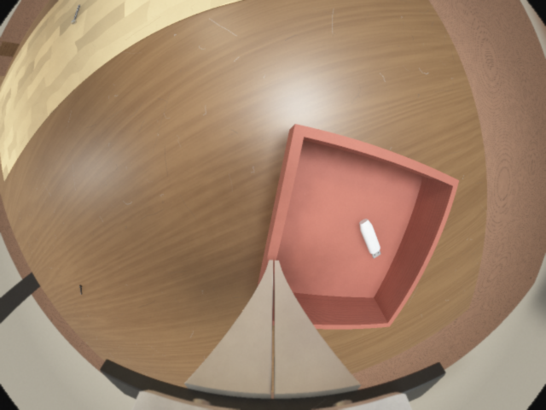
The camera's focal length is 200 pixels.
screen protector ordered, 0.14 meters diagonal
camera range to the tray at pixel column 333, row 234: 0.153 meters
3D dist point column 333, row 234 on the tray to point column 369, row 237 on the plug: 0.029 meters
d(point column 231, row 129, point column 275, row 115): 0.032 meters
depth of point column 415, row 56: 0.11 meters
